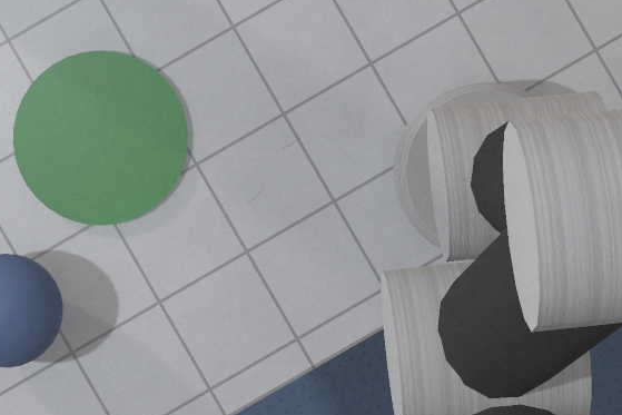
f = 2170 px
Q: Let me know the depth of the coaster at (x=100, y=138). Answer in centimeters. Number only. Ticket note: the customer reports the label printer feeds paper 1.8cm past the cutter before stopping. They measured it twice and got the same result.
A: 110.8
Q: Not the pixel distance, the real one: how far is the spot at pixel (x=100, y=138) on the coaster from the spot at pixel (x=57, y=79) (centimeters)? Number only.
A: 3.7
